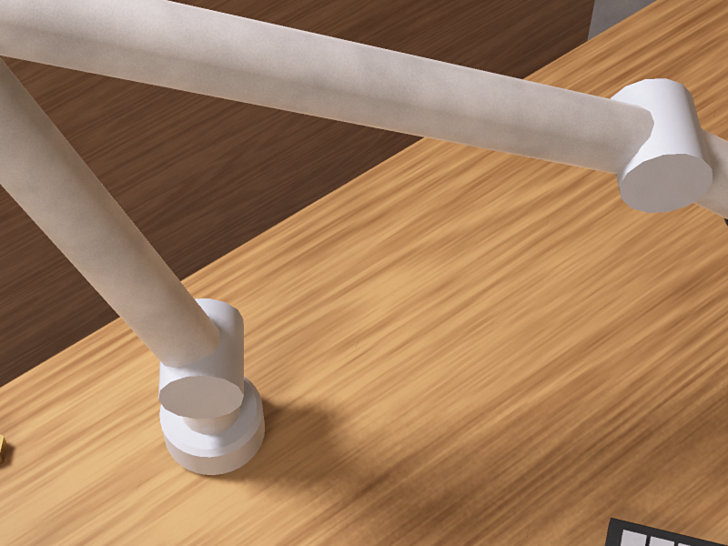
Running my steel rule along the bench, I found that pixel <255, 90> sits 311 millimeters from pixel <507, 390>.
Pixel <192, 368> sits 677 millimeters from the camera.
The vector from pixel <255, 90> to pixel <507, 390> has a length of 311 millimeters.
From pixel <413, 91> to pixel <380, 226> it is 295 millimeters.
